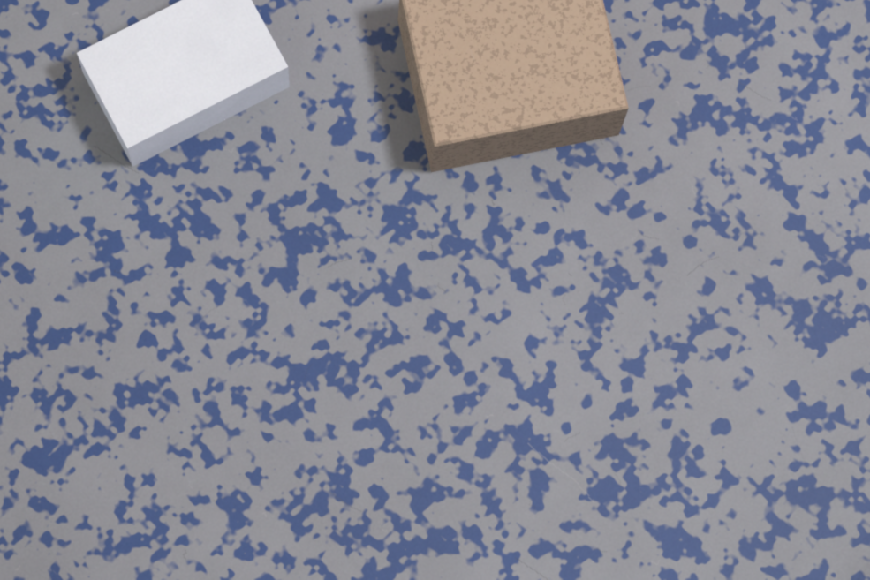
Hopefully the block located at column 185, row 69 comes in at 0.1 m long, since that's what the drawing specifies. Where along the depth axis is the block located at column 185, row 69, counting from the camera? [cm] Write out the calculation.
True size ≈ 6.1 cm
Endpoints: (104, 110), (266, 27)
Size in the image = √((266 - 104)² + (110 - 27)²) = 182 px
Focal length ≈ 2740 px
Distance from the camera = focal length × true size / size in the image = 2740 × 6.1 / 182 = 91.8 cm
